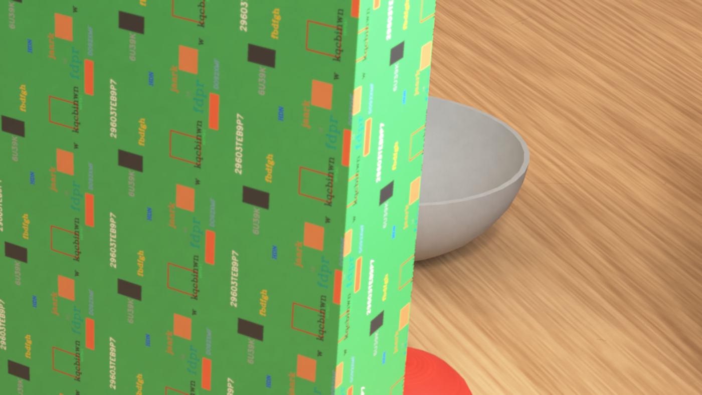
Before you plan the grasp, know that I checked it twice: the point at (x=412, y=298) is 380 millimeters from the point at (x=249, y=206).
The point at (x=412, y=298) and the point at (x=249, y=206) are 380 millimeters apart.
